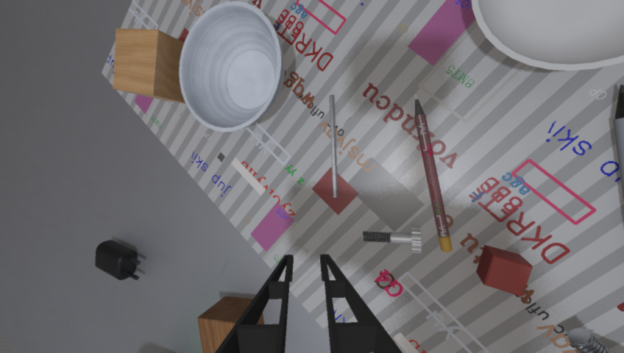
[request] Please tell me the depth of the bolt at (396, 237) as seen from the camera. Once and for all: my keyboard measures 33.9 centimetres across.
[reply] ~17.2 centimetres.
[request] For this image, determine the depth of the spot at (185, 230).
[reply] ~26.5 centimetres.
